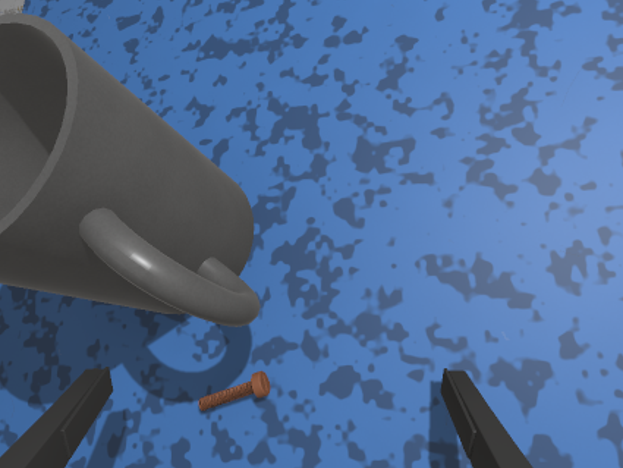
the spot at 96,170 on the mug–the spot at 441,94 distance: 13.8 centimetres.
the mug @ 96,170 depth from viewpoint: 10.5 centimetres.
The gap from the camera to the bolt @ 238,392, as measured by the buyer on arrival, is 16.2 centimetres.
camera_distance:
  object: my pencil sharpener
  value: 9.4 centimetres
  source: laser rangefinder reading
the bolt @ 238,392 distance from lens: 16.2 centimetres.
